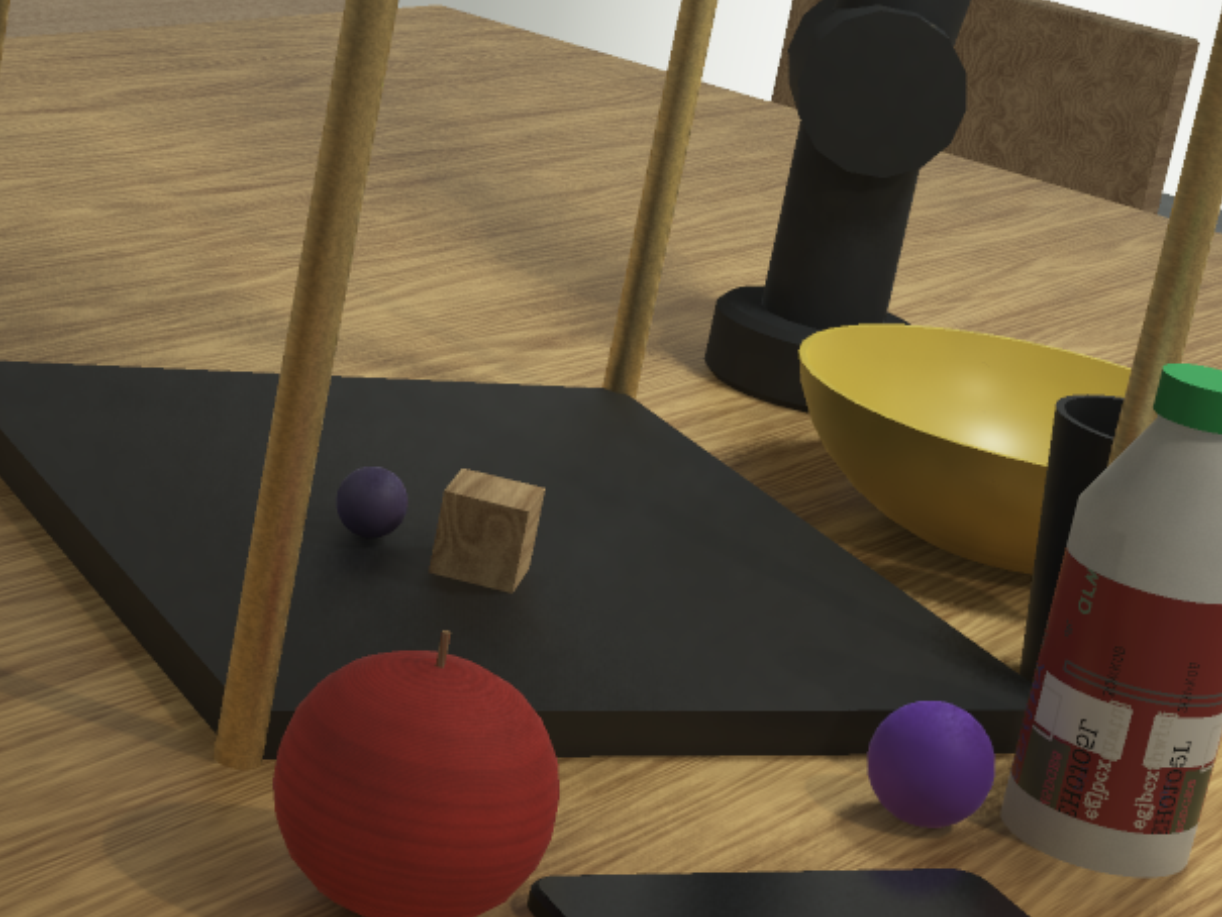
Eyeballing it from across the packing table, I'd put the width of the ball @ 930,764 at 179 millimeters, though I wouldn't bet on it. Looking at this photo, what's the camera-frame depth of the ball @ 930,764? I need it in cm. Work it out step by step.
Real size: about 3.9 cm
Edge pixels: (886, 719), (976, 809)
Size in the image = sqrt((976 - 886)^2 + (809 - 719)^2) = 127 px
Focal length: about 3290 px
Depth = focal length * real size / size in the image = 3290 * 3.9 / 127 = 101.0 cm
